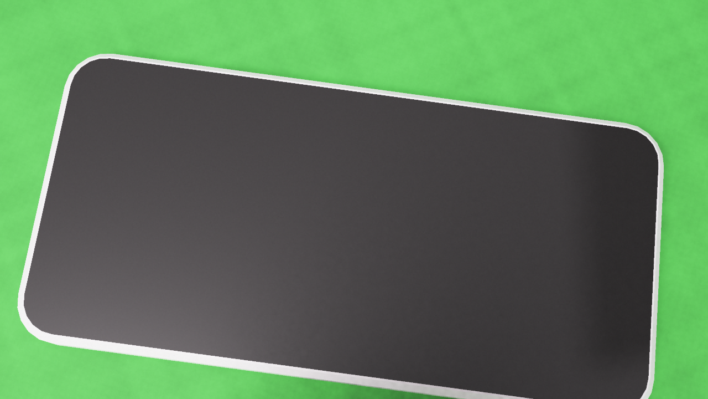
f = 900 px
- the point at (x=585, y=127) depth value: 234 mm
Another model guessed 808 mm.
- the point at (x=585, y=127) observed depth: 234 mm
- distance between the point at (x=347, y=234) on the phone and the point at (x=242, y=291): 29 mm
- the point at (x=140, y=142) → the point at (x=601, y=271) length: 120 mm
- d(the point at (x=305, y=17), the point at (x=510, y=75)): 58 mm
